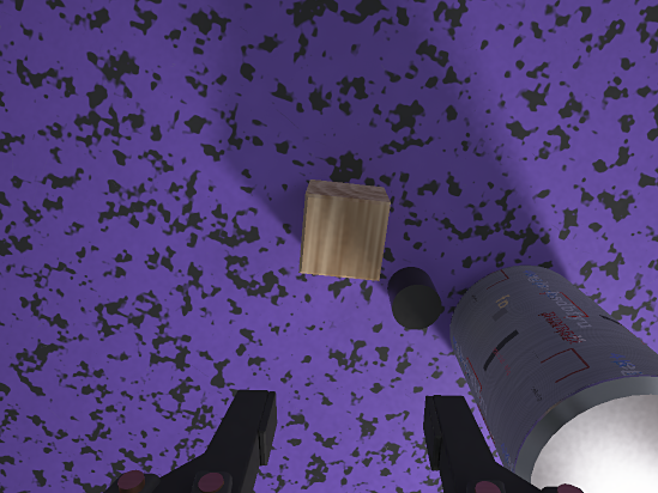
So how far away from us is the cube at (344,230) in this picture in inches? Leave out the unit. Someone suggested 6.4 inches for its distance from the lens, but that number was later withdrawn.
8
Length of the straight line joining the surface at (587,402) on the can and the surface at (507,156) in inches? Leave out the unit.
5
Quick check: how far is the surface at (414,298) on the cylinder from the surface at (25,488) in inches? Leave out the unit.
11
